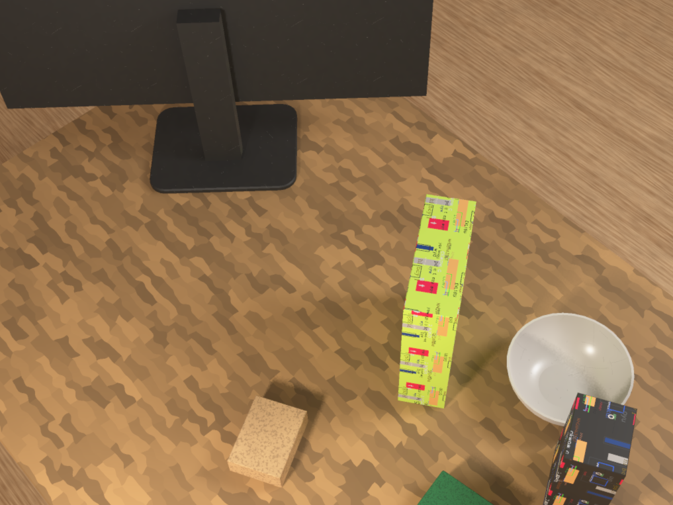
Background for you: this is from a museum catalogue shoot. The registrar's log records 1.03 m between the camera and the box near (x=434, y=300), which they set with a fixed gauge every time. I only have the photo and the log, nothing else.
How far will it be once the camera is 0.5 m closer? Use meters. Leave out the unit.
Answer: 0.53
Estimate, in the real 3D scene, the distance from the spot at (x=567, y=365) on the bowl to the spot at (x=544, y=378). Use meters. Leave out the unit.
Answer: 0.04
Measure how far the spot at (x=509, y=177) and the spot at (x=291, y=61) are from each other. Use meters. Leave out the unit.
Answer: 0.37
